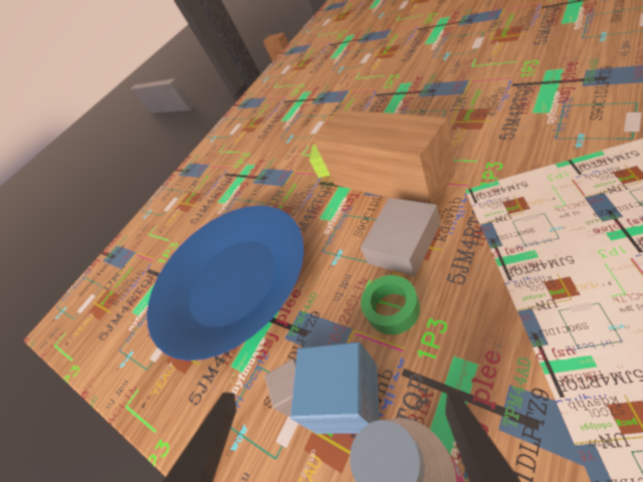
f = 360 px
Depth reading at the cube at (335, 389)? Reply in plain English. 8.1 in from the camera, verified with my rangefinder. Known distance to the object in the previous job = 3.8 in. The stated value is 8.1 in.
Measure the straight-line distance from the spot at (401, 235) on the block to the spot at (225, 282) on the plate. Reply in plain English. Straight line: 7.1 in.
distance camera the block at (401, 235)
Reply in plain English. 11 in from the camera.
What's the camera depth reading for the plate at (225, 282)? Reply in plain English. 13.9 in from the camera.
